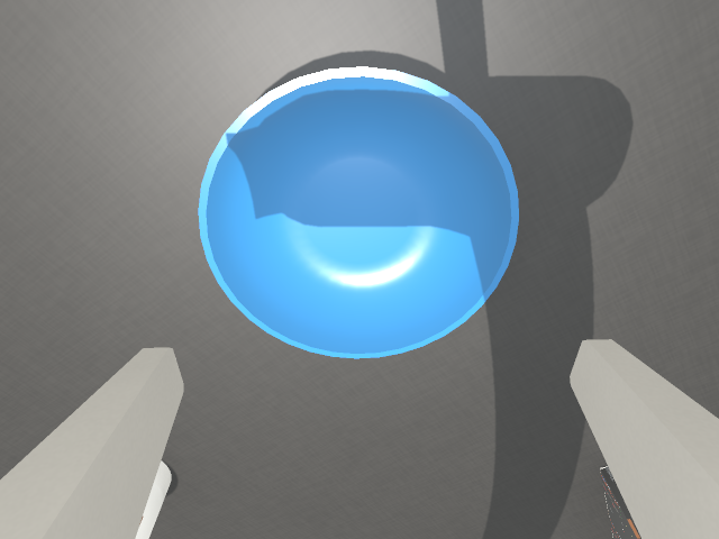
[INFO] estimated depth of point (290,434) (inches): 11
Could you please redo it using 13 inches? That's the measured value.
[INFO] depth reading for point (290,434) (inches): 13
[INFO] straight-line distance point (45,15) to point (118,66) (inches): 1.3
